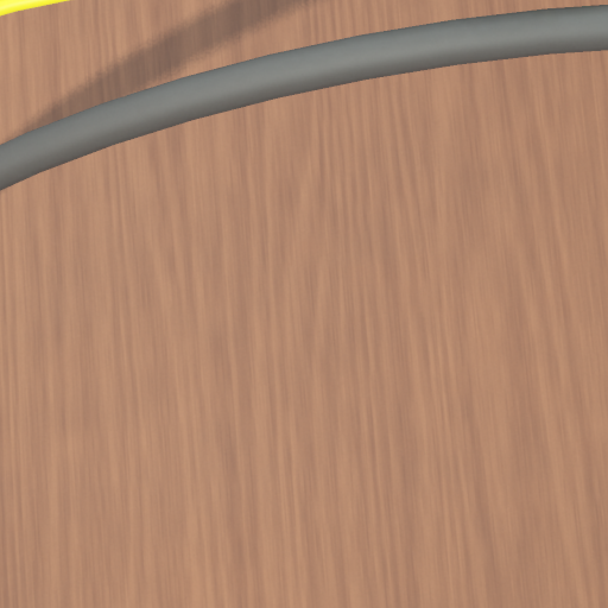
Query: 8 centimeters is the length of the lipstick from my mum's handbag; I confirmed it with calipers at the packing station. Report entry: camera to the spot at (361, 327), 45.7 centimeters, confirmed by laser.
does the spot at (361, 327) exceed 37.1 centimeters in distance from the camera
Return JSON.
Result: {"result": true}
